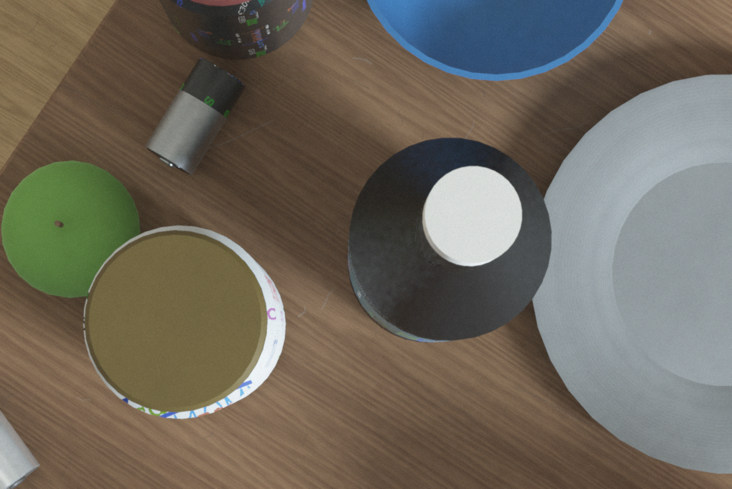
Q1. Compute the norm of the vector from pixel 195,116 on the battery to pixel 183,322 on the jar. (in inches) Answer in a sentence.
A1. Measured in 3D, the distance from pixel 195,116 on the battery to pixel 183,322 on the jar is 6 inches.

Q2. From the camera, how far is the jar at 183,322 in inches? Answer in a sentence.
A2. The distance between the lens and the jar at 183,322 is 27.3 inches.

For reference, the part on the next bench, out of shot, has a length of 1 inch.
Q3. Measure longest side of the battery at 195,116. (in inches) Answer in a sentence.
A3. The span of the battery at 195,116 along its longest direction is 2 inches.

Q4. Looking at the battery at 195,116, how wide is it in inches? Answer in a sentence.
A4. Width-wise, the battery at 195,116 comes in at 1 inch.

